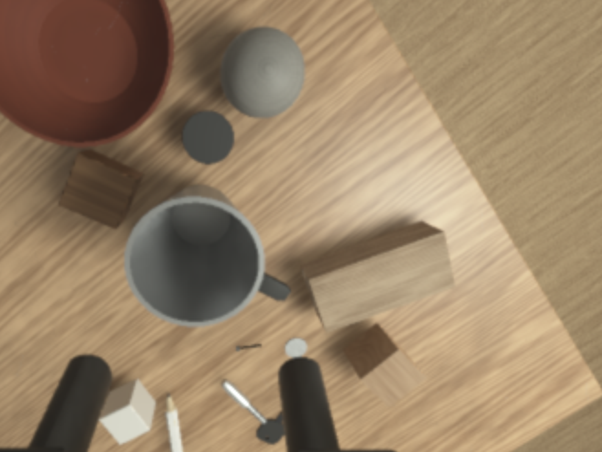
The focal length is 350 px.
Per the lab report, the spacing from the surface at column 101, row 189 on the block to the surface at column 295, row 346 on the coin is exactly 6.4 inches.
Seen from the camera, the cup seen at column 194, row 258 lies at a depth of 7.6 inches.
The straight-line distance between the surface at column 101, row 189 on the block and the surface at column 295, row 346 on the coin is 6.4 inches.
